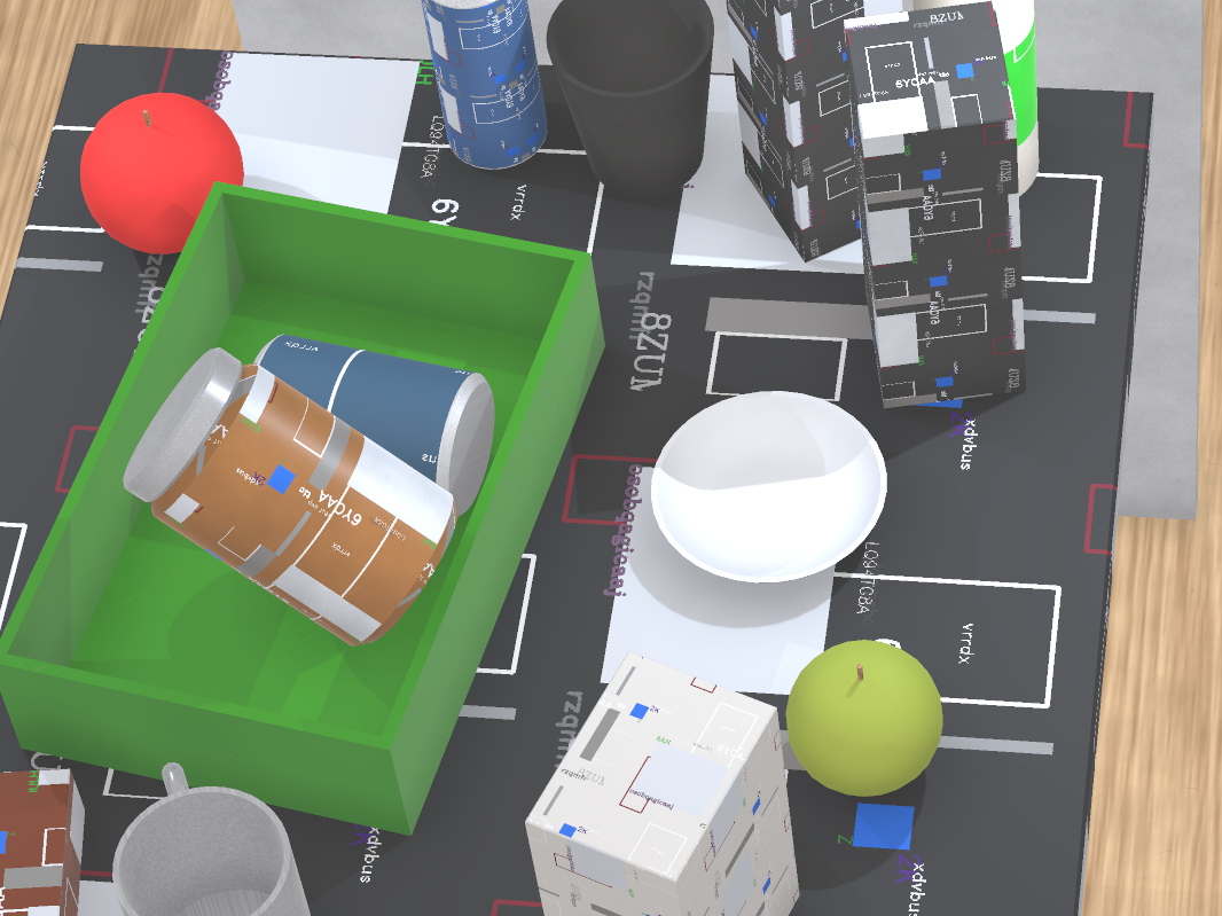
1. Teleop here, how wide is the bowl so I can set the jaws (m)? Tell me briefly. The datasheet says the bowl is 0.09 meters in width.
The width of the bowl is 0.09 meters.
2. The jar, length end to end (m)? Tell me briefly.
Along its longest axis, the jar measures 0.12 meters.
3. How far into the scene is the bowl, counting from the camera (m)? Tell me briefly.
Along the camera's viewing axis, the bowl is 1.76 meters out.
